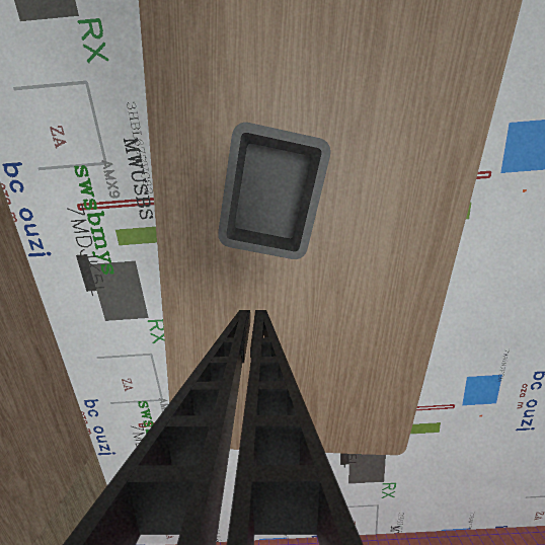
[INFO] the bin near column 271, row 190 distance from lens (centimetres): 31.4
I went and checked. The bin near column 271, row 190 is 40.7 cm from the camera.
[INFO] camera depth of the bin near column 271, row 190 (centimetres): 40.7
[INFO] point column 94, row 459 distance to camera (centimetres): 215.3
